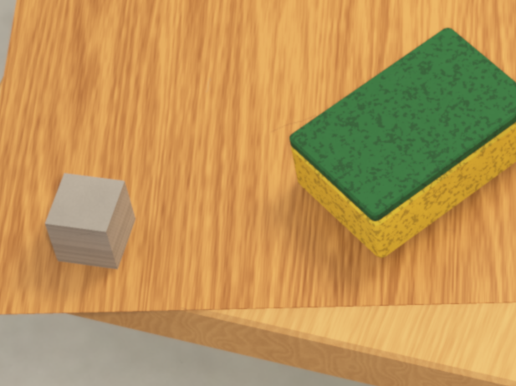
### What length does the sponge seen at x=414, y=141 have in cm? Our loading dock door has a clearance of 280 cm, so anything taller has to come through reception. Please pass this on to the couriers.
10.1

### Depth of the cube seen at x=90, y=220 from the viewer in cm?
102.9

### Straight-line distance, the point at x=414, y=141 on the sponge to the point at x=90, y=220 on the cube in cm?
14.6

